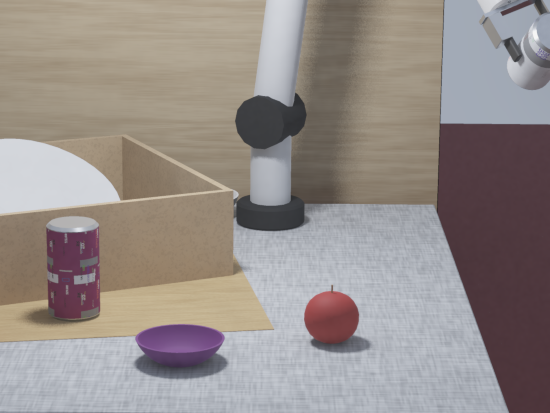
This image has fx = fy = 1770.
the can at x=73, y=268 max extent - 0.13m.
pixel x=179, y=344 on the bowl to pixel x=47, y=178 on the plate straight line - 0.5m.
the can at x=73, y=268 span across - 0.07m.
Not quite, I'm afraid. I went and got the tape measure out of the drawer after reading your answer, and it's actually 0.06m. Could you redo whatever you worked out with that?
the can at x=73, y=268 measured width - 0.06m.
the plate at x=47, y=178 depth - 2.32m.
